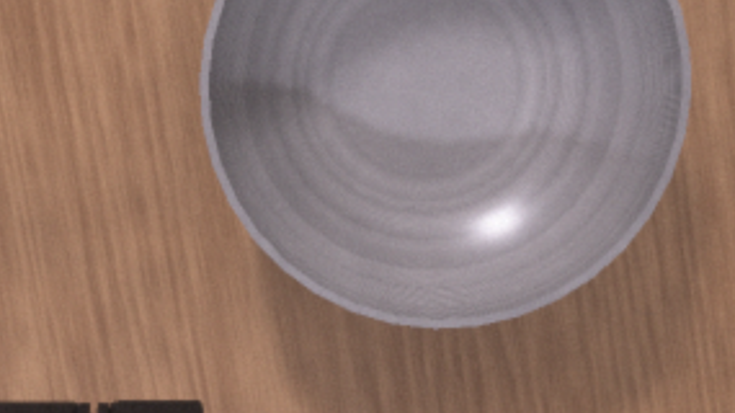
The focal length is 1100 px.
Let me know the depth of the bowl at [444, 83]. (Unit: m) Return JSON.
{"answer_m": 0.422}
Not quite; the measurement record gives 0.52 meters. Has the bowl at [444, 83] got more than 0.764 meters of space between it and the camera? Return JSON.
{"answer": false}
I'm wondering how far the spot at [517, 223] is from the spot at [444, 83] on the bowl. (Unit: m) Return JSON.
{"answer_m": 0.072}
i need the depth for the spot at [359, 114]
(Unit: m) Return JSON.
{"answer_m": 0.518}
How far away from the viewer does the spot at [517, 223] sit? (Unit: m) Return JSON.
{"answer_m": 0.52}
